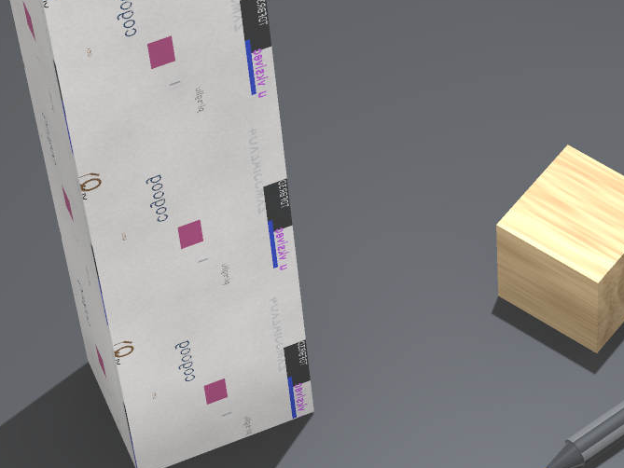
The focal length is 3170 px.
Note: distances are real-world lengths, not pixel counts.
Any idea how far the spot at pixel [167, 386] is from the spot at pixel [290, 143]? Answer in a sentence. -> As the crow flies, the spot at pixel [167, 386] to the spot at pixel [290, 143] is 10.7 centimeters.
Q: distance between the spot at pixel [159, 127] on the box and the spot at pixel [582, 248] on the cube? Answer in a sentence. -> The straight-line distance between the spot at pixel [159, 127] on the box and the spot at pixel [582, 248] on the cube is 14 centimeters.
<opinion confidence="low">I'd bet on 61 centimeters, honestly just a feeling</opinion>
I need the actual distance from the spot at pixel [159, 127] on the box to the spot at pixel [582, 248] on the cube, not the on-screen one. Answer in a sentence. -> As the crow flies, the spot at pixel [159, 127] on the box to the spot at pixel [582, 248] on the cube is 14 centimeters.
